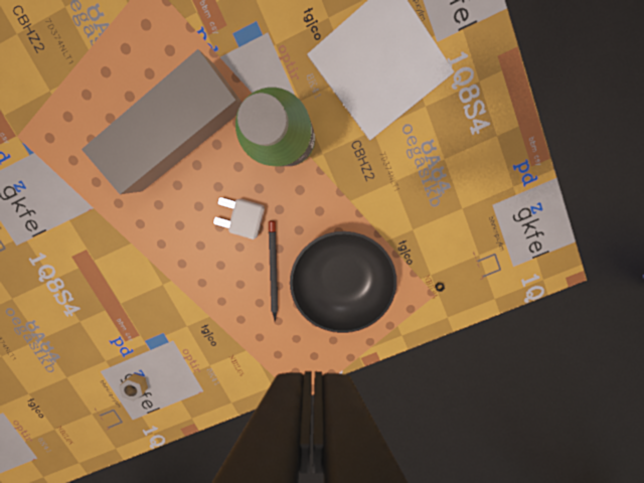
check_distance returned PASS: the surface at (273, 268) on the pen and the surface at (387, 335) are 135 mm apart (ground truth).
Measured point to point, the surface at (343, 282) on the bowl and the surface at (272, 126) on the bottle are 182 mm apart.
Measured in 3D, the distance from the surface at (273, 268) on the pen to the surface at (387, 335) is 135 mm.
